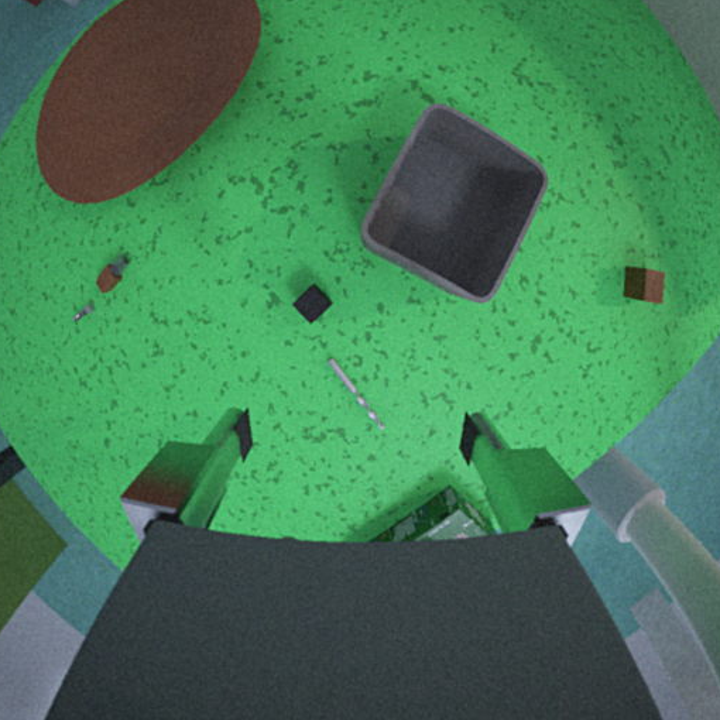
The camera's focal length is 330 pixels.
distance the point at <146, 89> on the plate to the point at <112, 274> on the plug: 17.1 cm.
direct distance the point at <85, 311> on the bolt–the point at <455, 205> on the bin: 32.7 cm.
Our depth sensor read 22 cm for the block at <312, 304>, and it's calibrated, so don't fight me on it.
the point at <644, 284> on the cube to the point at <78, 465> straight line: 61 cm.
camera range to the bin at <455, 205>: 21.7 cm.
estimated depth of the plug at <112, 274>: 21.7 cm.
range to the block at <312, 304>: 22 cm.
